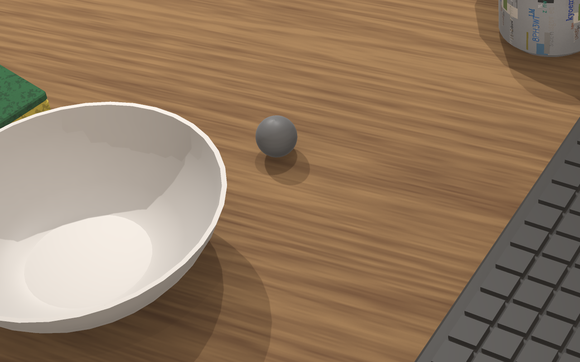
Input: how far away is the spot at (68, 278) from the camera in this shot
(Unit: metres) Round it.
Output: 0.71 meters
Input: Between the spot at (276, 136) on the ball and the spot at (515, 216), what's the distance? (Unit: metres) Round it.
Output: 0.16 meters
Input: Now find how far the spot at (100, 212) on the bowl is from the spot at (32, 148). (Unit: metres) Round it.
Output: 0.06 meters
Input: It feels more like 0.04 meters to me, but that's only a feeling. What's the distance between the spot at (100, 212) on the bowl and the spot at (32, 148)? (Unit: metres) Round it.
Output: 0.06 meters
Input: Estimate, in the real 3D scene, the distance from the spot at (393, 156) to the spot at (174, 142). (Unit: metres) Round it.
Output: 0.14 meters
